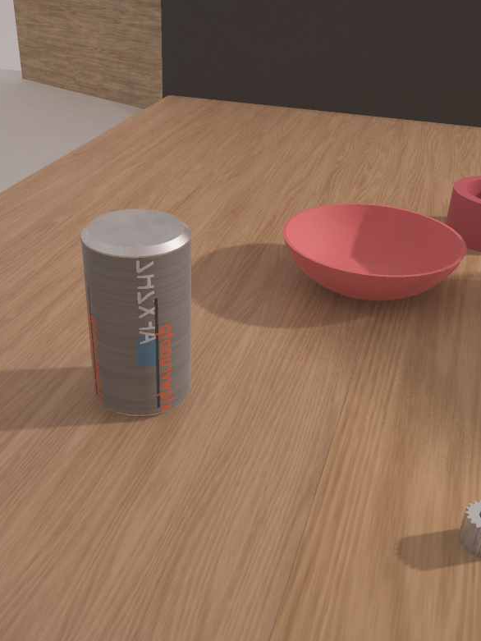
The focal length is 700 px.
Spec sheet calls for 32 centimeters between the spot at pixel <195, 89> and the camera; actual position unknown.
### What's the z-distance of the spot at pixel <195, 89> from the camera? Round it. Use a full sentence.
The distance between the lens and the spot at pixel <195, 89> is 122 centimeters.

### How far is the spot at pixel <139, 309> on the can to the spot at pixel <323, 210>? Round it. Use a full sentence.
The spot at pixel <139, 309> on the can and the spot at pixel <323, 210> are 31 centimeters apart.

